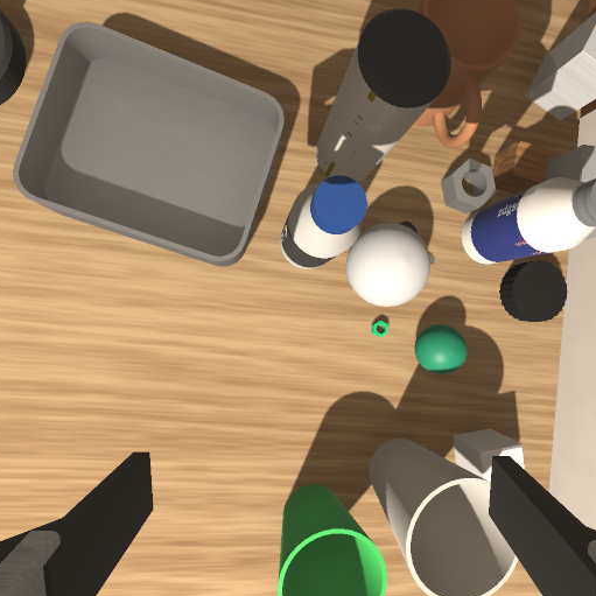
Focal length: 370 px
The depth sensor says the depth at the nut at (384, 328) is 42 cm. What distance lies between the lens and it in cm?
42

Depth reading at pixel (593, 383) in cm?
87.4

